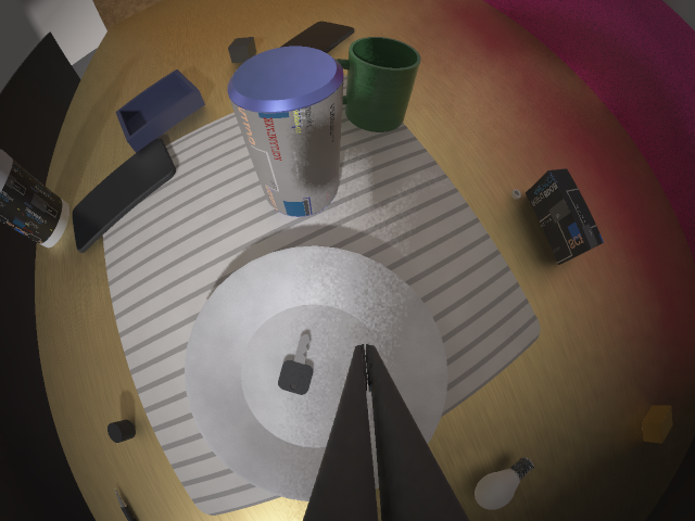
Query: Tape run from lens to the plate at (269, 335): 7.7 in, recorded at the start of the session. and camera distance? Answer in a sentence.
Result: That's 7.7 in.
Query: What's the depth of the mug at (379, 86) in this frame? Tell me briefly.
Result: Depth: 8.3 in.
